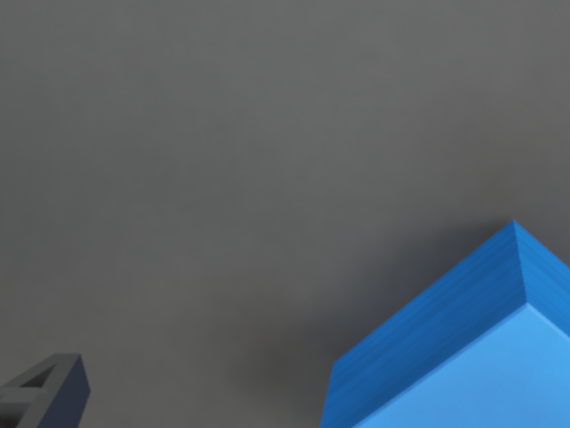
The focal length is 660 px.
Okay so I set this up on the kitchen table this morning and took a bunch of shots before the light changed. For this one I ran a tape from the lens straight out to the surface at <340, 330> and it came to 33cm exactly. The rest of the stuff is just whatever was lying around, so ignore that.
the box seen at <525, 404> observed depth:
25.3cm
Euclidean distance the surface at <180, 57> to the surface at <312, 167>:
7.2cm
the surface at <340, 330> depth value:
33cm
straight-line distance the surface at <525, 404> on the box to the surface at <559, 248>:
6.9cm
